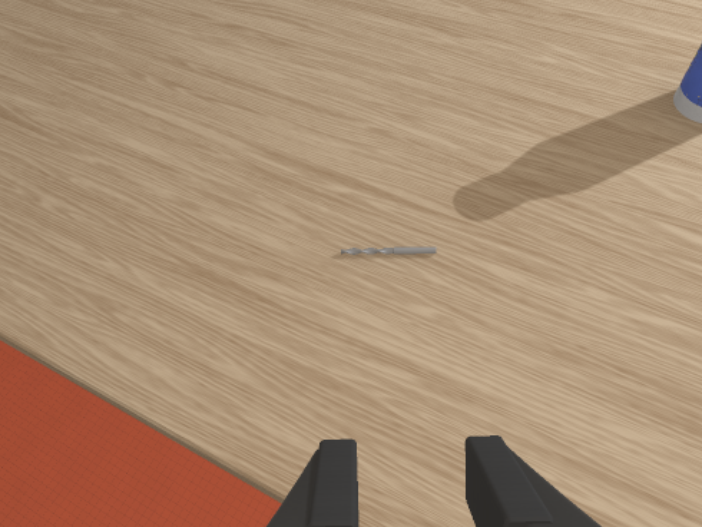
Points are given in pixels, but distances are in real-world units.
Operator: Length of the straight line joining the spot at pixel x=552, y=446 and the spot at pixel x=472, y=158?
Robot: Around 23.6cm.
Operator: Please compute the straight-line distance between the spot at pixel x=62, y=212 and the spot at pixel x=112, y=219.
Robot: Around 4.4cm.
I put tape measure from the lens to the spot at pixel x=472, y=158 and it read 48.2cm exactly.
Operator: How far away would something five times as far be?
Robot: 241cm.
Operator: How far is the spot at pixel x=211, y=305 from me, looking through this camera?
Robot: Around 41.6cm.
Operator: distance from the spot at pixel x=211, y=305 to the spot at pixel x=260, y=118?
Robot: Around 19.1cm.
